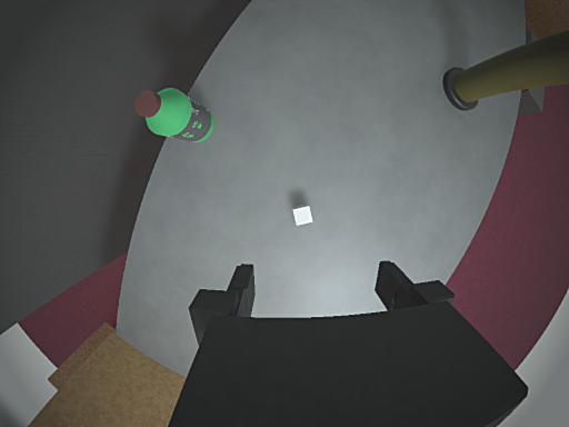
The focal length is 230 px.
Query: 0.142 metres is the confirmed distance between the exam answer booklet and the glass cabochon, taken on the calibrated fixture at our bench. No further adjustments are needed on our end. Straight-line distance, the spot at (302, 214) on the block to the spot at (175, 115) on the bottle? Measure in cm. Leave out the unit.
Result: 23
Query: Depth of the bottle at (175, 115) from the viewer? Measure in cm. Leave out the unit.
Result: 23.5
